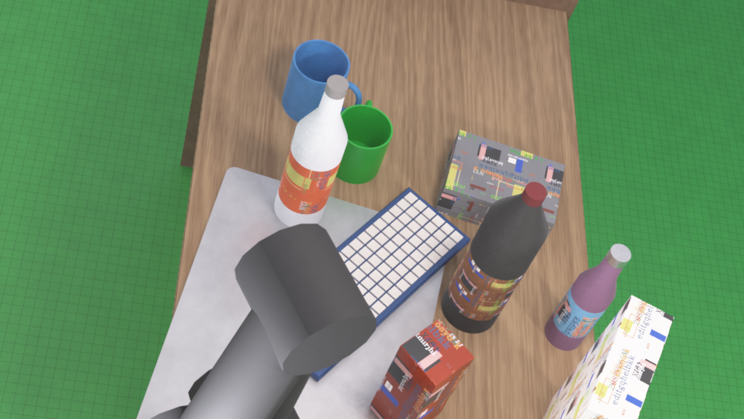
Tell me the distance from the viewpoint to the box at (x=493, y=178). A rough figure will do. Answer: 197 centimeters
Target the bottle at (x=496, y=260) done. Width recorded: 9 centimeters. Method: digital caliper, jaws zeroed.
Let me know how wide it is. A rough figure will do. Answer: 9 centimeters
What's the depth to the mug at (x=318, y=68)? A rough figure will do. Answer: 217 centimeters
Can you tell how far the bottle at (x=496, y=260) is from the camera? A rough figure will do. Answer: 182 centimeters
